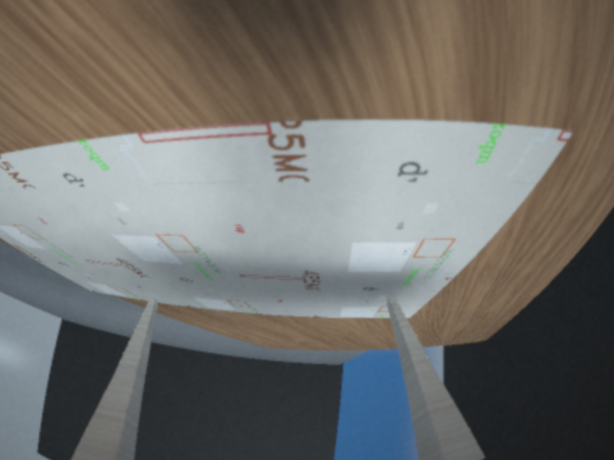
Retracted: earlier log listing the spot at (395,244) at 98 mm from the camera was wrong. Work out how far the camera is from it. 124 mm
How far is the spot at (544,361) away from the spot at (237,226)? 625 mm
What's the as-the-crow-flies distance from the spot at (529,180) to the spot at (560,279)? 540 mm
